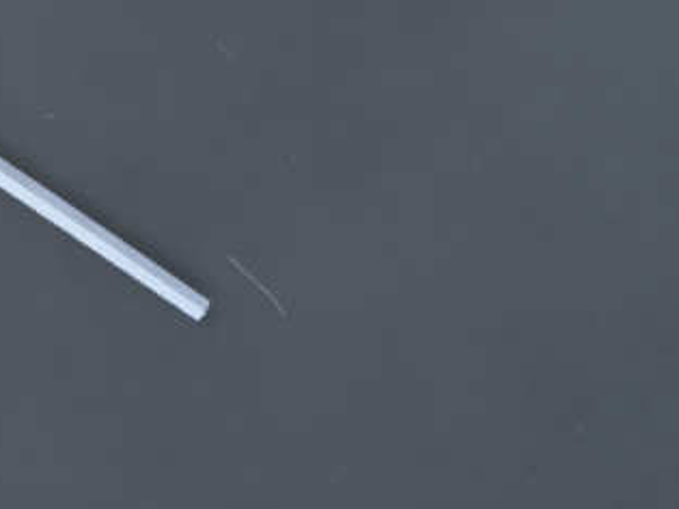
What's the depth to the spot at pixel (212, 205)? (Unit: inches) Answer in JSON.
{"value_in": 8.7}

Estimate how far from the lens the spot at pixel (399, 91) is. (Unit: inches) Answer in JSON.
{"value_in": 8.4}

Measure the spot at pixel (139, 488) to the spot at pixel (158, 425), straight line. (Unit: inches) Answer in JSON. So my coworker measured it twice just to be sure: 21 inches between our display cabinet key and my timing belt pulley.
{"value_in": 1.2}

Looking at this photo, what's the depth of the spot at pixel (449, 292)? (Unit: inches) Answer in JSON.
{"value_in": 9.6}

